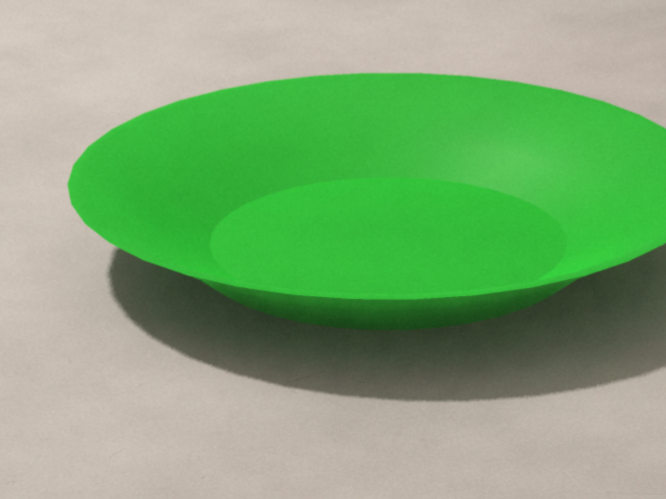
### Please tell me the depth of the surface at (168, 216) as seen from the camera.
801mm

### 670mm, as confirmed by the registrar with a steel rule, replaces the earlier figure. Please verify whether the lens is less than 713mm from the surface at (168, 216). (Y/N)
Y

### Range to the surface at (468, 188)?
697mm

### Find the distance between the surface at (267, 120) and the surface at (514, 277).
88mm

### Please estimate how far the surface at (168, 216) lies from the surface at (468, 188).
71mm

